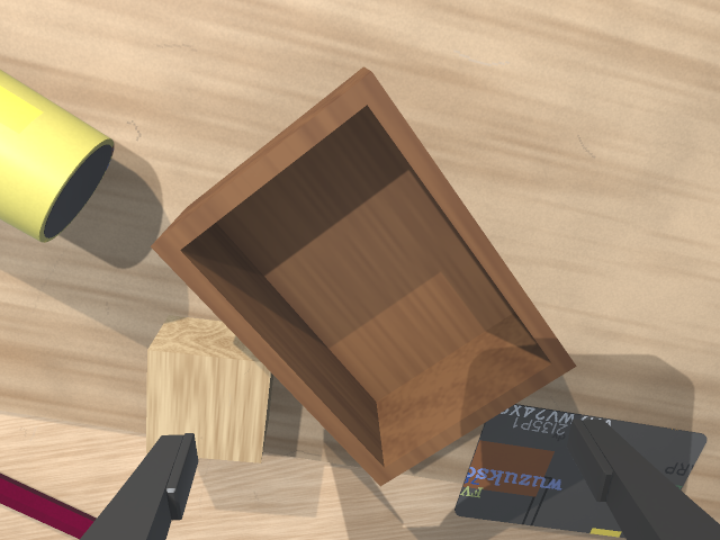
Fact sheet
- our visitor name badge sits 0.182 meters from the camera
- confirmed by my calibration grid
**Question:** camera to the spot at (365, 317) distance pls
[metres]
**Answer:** The spot at (365, 317) sits about 0.182 meters away.

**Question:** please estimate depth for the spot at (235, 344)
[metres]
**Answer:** 0.171 meters from the camera.

